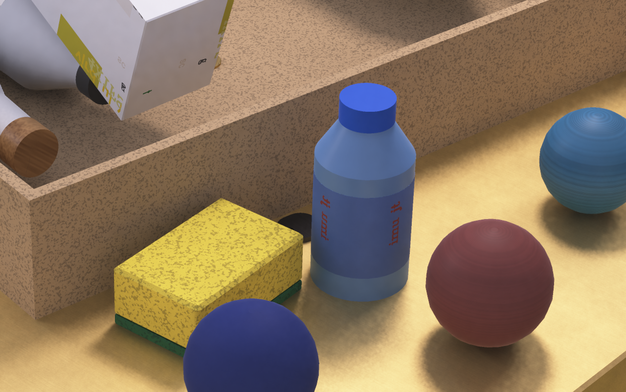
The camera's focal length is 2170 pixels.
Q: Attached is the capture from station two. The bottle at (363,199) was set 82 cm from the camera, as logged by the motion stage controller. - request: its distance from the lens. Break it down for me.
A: Distance = 82.0 cm, as given
There's nothing to calculate: the depth is 82.0 cm.
